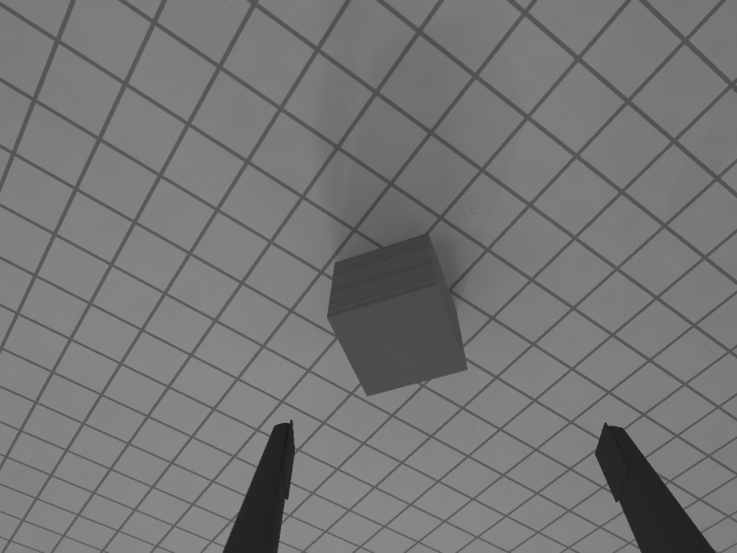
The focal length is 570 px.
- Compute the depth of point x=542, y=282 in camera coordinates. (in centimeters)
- It's 16.3cm away.
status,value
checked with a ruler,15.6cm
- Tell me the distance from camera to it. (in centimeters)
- It's 15.6cm away.
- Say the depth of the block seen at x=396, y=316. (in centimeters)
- The depth is 13.2cm.
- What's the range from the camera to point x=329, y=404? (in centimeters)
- The depth is 18.2cm.
